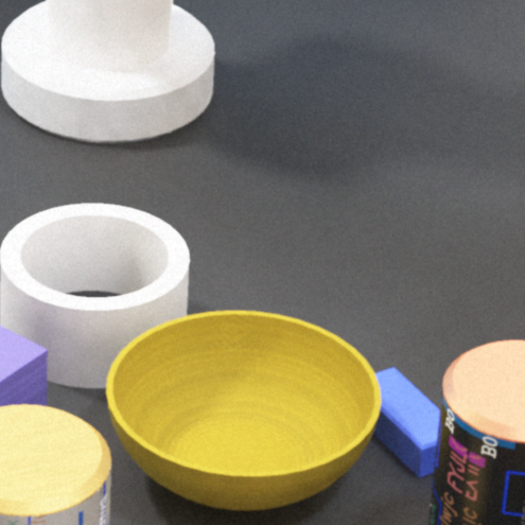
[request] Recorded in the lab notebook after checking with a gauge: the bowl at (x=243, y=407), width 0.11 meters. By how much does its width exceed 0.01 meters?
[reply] 0.1 meters
